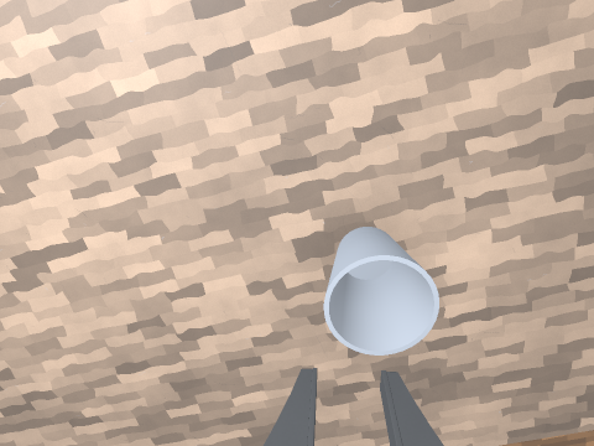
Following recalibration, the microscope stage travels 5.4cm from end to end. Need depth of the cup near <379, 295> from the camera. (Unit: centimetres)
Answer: approximately 24.9cm
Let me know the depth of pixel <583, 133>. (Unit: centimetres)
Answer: approximately 22.3cm
